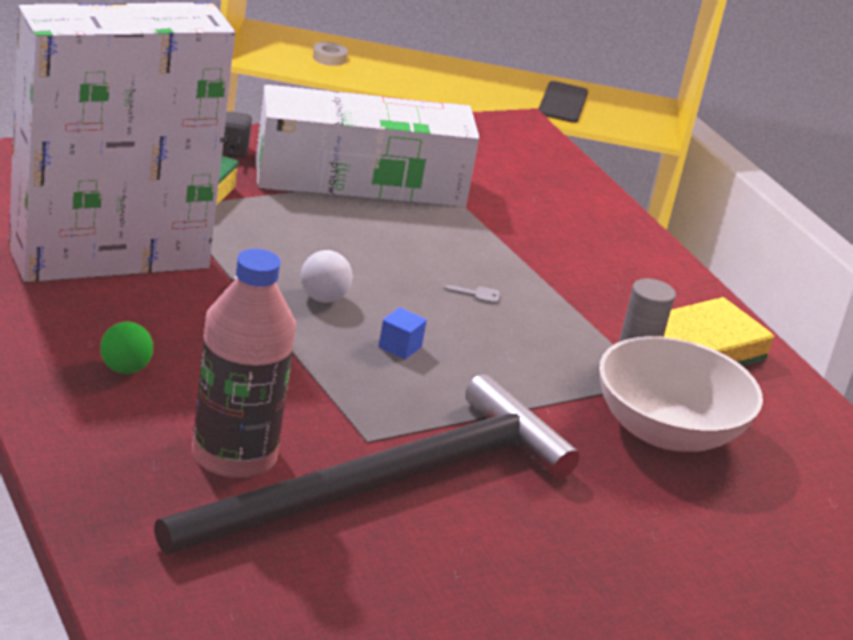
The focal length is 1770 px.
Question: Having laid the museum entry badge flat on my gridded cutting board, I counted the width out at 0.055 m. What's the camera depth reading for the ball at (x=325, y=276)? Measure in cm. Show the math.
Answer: Physical size ≈ 4.3 cm
Opposite edges: (300, 276), (351, 276)
Size in the image = 351 - 300 = 51 px
Distance = focal length · physical size / size in the image = 1770 · 4.3 / 51 = 149.2 cm
